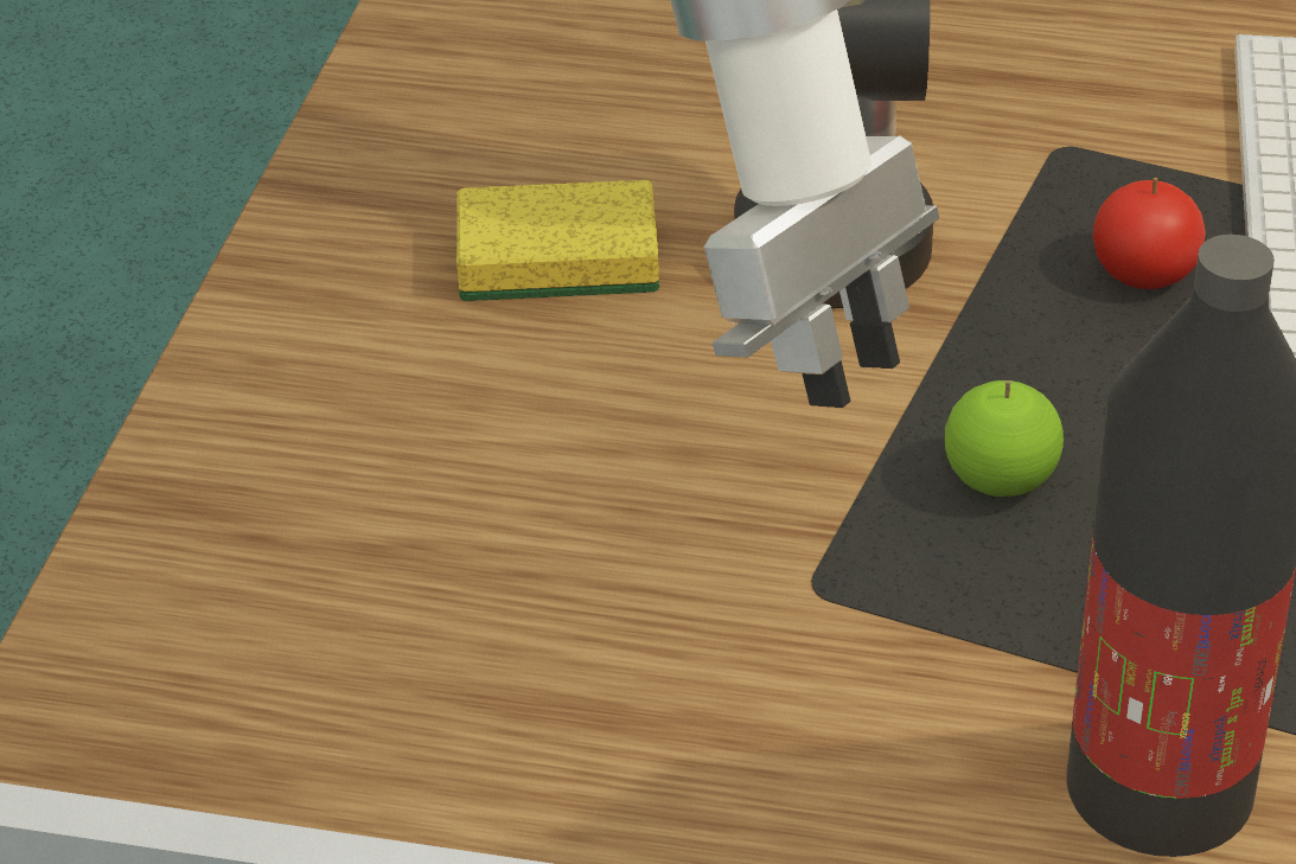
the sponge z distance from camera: 1550 millimeters.
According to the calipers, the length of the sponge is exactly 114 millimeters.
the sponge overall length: 114 millimeters.
